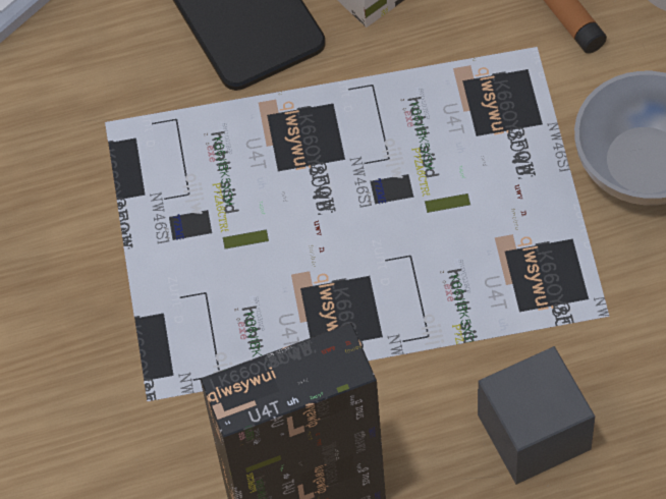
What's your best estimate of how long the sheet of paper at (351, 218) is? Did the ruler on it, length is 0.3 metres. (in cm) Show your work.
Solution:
True size: about 30.0 cm (as stated)
There's nothing to calculate: the length is 30.0 cm.
